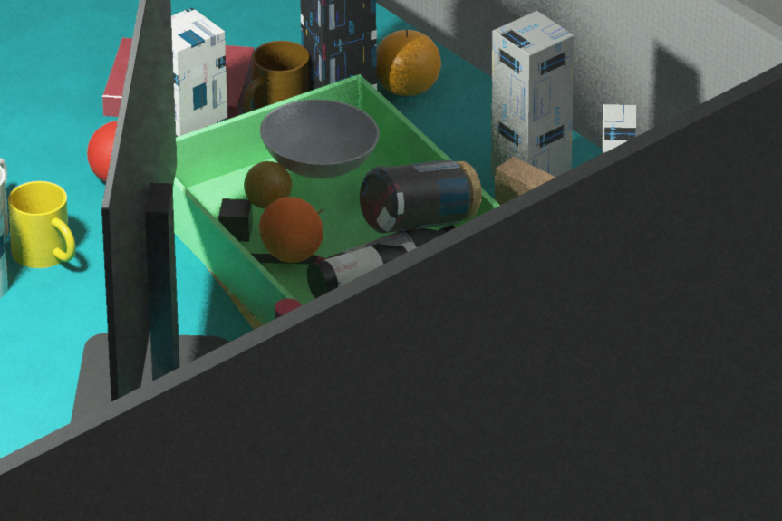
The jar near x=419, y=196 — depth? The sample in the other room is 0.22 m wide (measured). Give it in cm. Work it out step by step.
Actual size: about 7.4 cm
Endpoints: (416, 164), (424, 228)
Apparent size = sqrt((424 - 416)^2 + (228 - 164)^2) = 64 px
Focal length: about 4740 px
Depth = focal length * actual size / apparent size = 4740 * 7.4 / 64 = 548.1 cm
